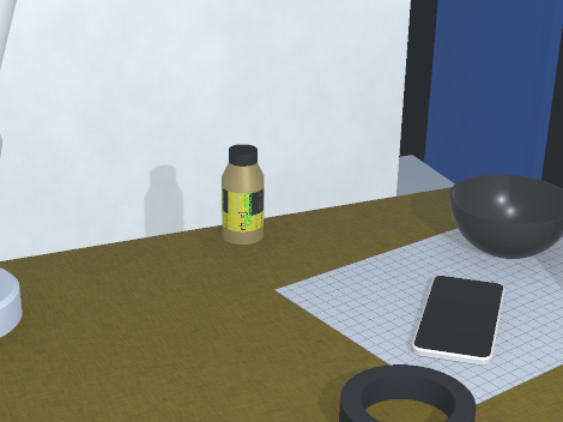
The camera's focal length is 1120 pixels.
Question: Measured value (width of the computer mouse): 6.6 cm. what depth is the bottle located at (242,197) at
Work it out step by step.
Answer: Actual span ~ 4.4 cm
Endpoints: (222, 194), (264, 194)
Apparent span = 264 - 222 = 42 px
Depth = focal length * actual span / apparent span = 1120 * 4.4 / 42 = 117.3 cm
